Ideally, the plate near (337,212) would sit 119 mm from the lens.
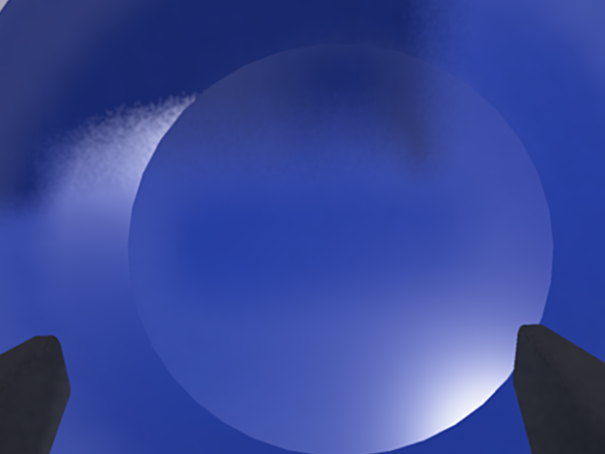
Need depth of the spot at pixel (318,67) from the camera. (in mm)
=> 181 mm
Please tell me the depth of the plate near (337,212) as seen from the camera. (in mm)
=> 189 mm
